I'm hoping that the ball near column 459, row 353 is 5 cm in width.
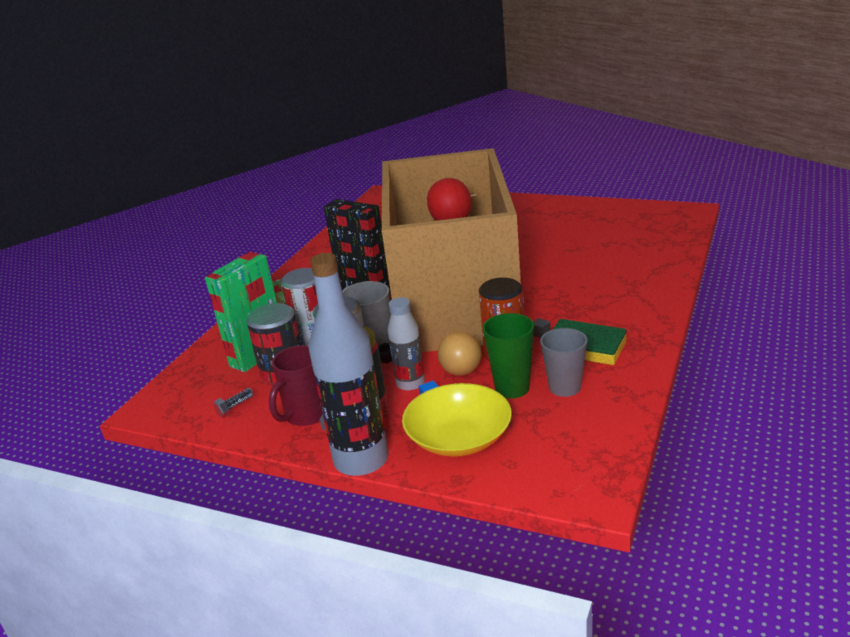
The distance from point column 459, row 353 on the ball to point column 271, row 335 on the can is 28 cm.
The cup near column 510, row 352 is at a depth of 114 cm.
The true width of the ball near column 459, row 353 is 6 cm.
